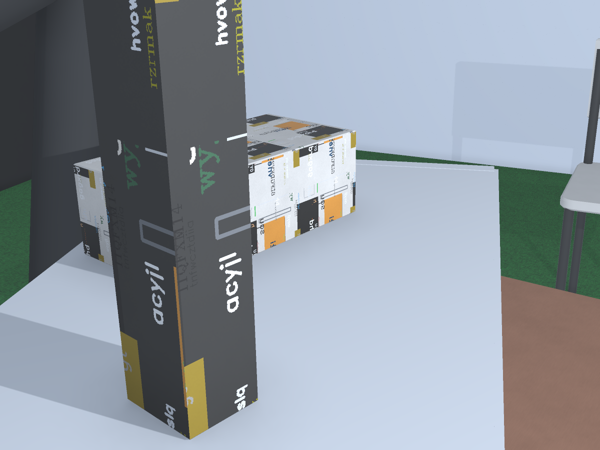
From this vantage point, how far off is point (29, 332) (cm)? 40.9cm
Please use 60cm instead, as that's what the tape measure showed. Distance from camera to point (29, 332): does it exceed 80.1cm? no
